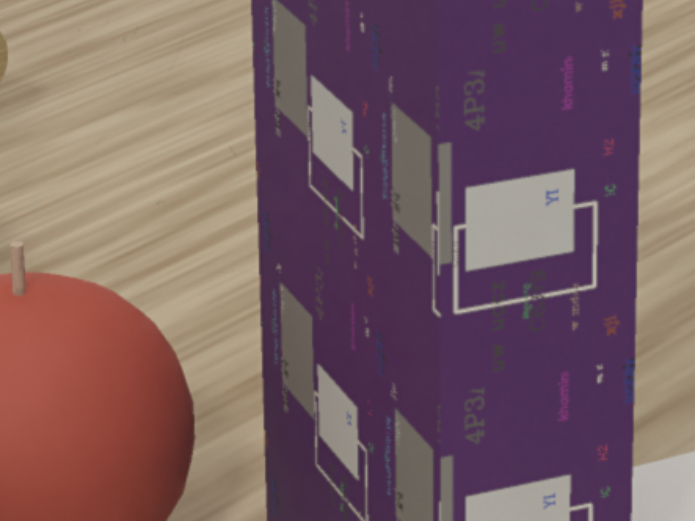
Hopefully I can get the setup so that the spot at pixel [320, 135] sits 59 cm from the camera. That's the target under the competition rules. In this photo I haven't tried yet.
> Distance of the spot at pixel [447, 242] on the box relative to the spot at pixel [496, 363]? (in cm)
2.6 cm
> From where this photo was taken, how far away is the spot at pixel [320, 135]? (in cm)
57.4 cm
